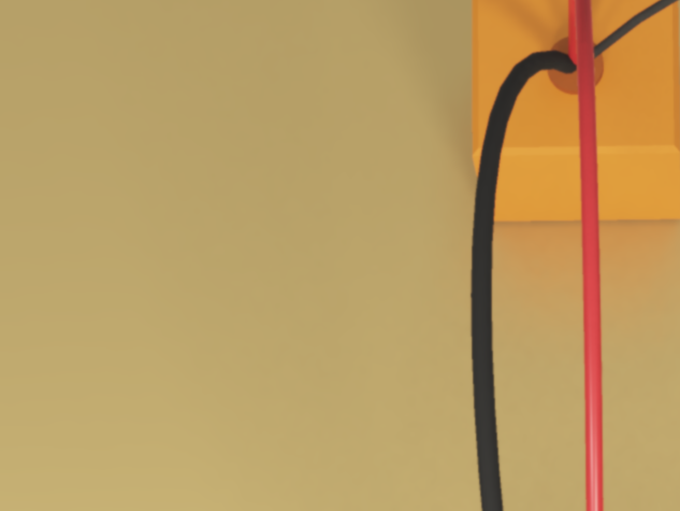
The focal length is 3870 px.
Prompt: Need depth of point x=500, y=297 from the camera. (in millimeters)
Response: 1301 mm

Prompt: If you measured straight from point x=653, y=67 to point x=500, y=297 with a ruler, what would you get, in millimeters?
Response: 121 mm

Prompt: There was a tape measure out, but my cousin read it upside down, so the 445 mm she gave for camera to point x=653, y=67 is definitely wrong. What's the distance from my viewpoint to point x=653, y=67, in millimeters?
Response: 1215 mm

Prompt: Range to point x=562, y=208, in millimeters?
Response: 1285 mm

